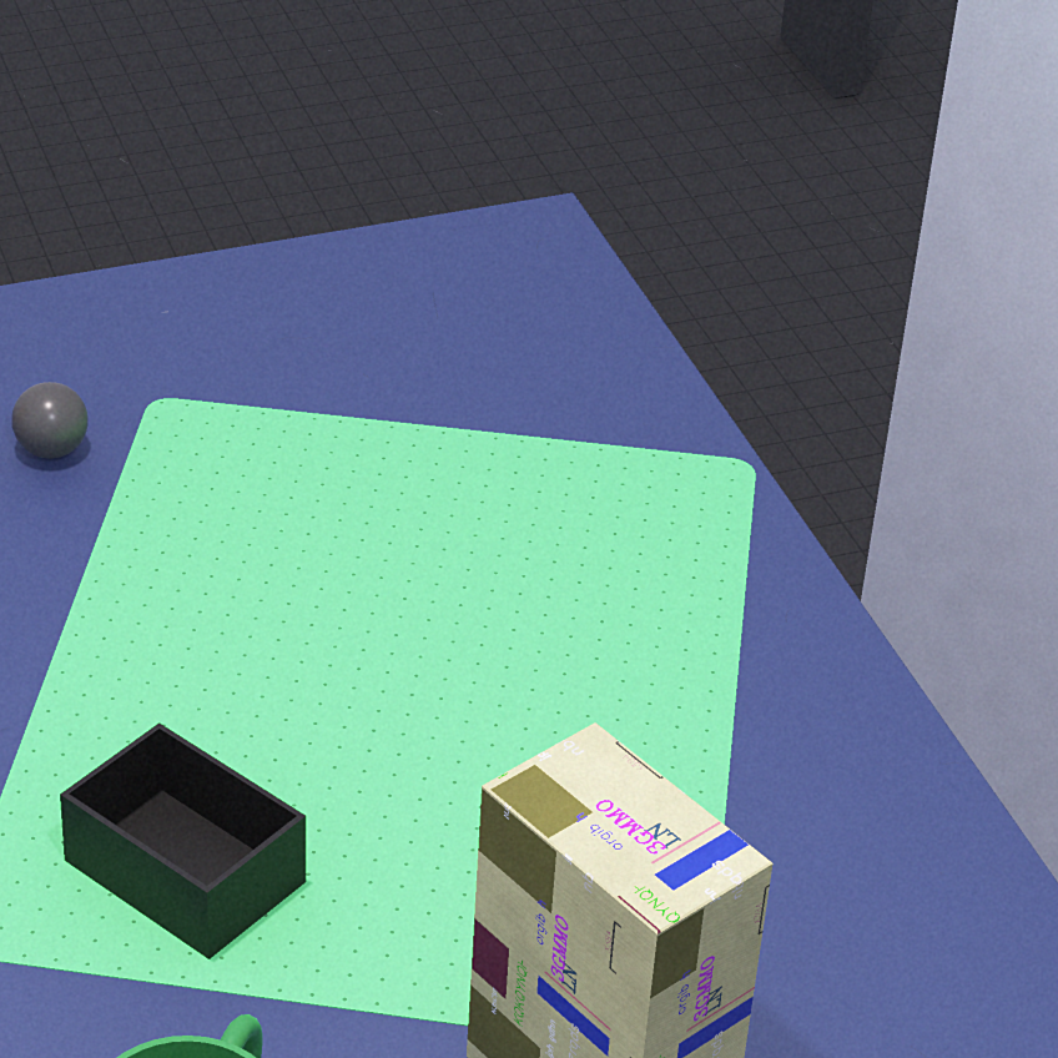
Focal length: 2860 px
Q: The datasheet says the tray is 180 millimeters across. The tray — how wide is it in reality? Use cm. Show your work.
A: True size ≈ 18.0 cm (given)
There's nothing to calculate: the width is 18.0 cm.
